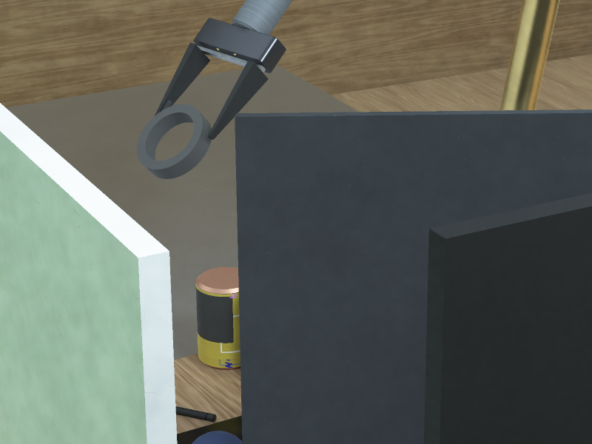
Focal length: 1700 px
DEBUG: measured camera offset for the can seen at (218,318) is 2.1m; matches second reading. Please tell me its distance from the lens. 2.1m
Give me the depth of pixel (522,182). 1.63m
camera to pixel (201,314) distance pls 2.11m
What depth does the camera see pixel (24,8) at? 4.65m
